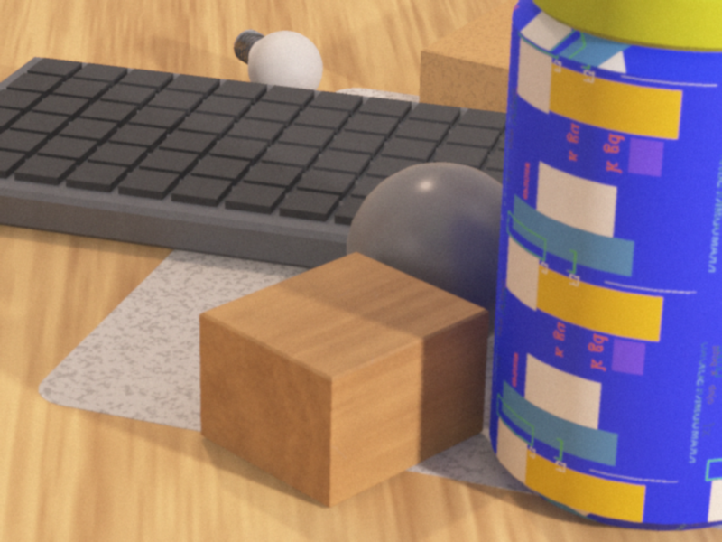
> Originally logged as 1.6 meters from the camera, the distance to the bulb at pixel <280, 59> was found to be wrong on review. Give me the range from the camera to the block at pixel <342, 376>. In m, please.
0.527 meters.
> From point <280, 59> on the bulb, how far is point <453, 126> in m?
0.08 meters.
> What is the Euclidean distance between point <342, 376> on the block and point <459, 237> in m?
0.081 meters.
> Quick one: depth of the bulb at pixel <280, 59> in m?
0.794 meters.
